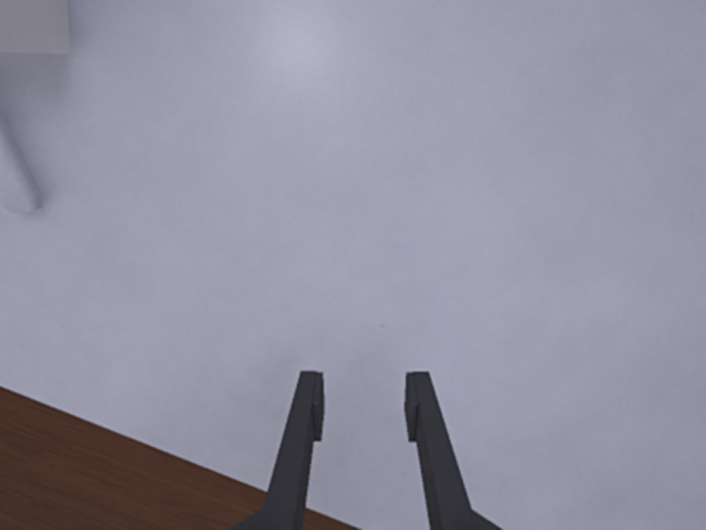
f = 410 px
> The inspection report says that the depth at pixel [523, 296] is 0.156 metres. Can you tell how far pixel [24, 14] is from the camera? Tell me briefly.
That's 0.098 metres.
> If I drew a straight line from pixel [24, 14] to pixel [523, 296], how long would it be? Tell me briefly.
Straight line: 0.169 metres.
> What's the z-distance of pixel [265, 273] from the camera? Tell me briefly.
0.15 metres.
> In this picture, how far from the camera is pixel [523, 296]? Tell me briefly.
It's 0.156 metres away.
